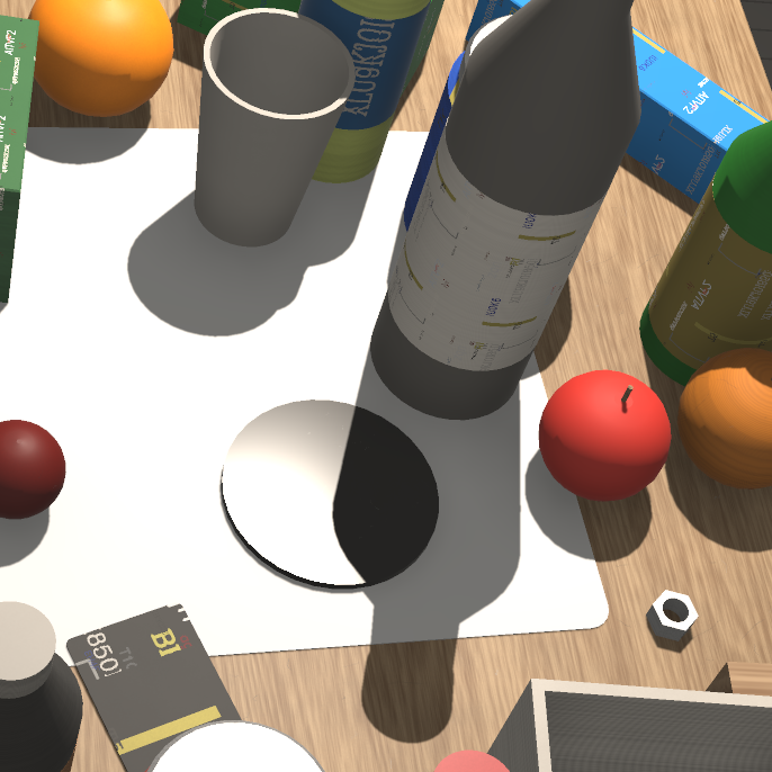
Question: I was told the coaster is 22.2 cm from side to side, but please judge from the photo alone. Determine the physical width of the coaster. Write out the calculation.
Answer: Depth ≈ 91.1 cm
Edge pixels: (225, 459), (433, 529)
Apparent span = √((433 − 225)² + (529 − 459)²) = 219 px
Focal length ≈ 1990 px
Actual span = depth × apparent span / focal length = 91.1 × 219 / 1990 = 10.0 cm
